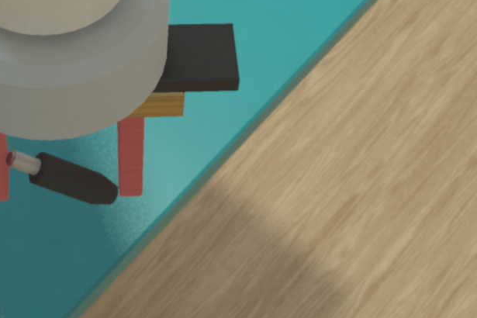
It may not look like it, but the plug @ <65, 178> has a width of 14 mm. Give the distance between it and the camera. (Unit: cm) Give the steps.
Real span: about 1.4 cm (as stated)
Endpoints: (56, 192), (67, 160)
Span in the image = sqrt((67 - 56)^2 + (192 - 160)^2) = 34 px
Focal length: about 1000 px
Depth = focal length * real span / span in the image = 1000 * 1.4 / 34 = 41.2 cm
